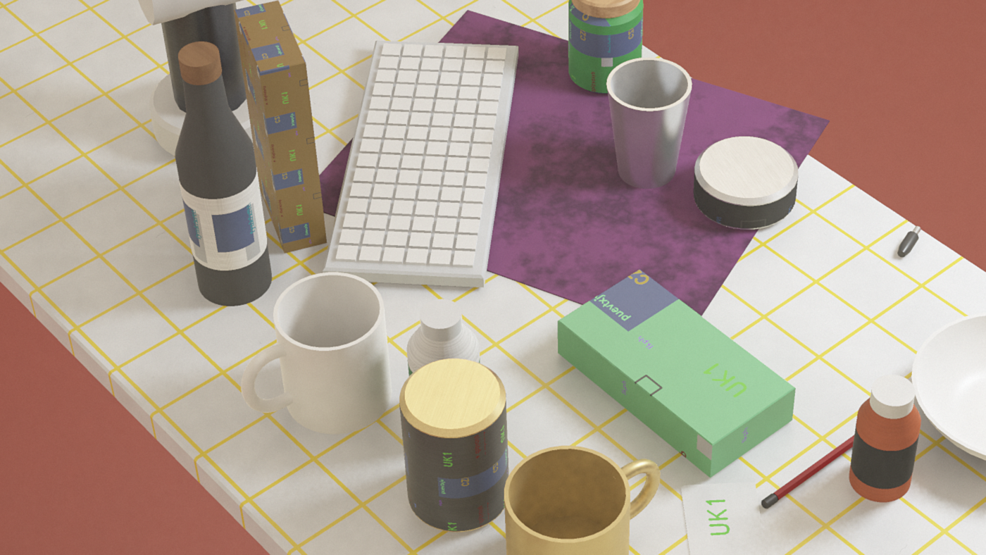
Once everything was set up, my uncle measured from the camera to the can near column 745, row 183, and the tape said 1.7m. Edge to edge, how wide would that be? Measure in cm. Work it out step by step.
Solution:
Depth: about 170.0 cm (your figure)
Endpoints: (694, 183), (797, 183)
Span in the image = 797 - 694 = 103 px
Focal length: about 2070 px
Real span = depth * span in the image / focal length = 170.0 * 103 / 2070 = 8.5 cm
